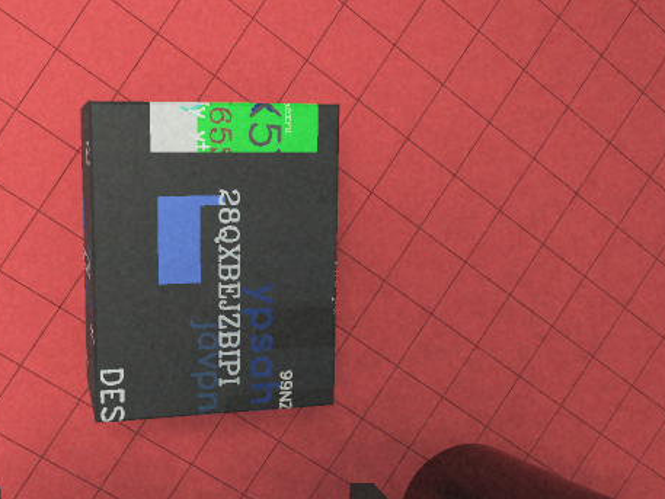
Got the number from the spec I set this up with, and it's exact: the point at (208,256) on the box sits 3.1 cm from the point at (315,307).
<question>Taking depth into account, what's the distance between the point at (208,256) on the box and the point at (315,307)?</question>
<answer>I get 3.1 cm.</answer>
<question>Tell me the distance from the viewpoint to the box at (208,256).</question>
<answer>That's 19.1 cm.</answer>
